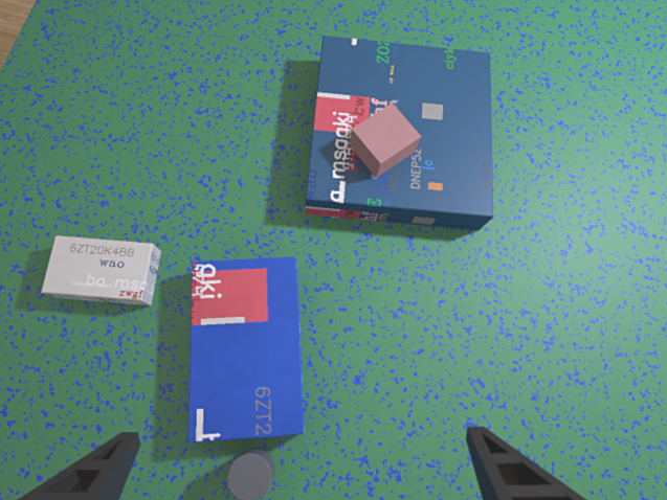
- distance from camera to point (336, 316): 37 centimeters.
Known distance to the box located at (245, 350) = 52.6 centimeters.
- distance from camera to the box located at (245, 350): 52.6 centimeters.
